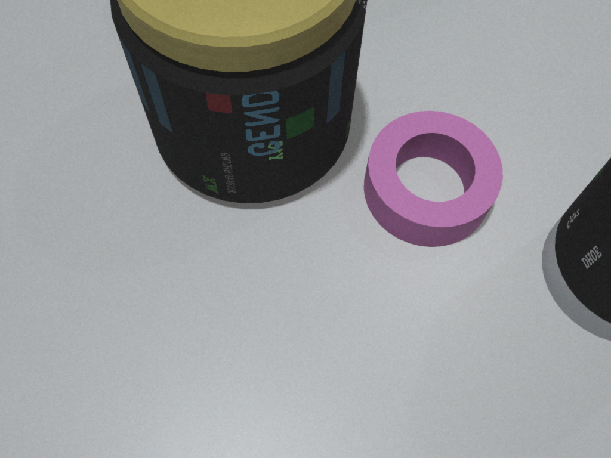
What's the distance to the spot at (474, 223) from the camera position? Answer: 10.2 inches
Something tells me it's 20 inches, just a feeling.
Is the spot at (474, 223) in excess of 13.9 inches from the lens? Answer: no
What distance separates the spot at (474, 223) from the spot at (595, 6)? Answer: 5.9 inches
